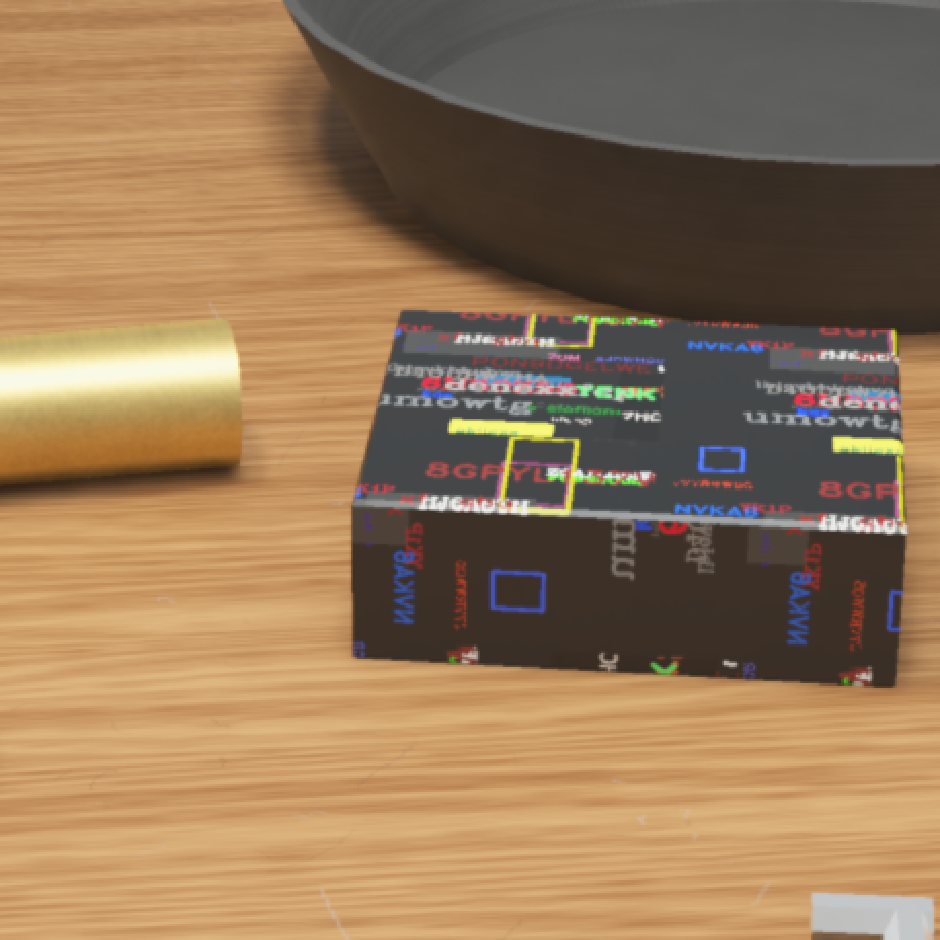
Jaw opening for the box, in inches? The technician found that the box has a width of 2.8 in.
2.8 in wide.
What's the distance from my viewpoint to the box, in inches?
It's 18.7 in away.
